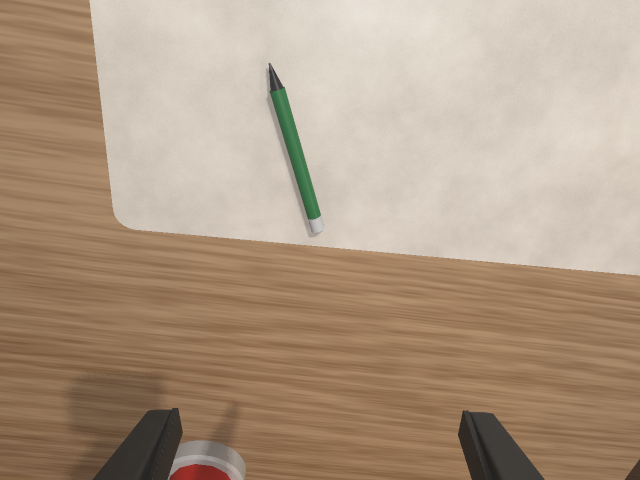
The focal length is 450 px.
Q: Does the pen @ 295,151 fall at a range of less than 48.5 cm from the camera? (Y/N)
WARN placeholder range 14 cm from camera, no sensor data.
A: Y
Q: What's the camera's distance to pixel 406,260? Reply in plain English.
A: Around 38.1 cm.
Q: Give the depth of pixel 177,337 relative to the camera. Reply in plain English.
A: It's 41.7 cm away.
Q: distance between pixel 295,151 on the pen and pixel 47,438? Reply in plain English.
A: My estimate is 41.2 cm.
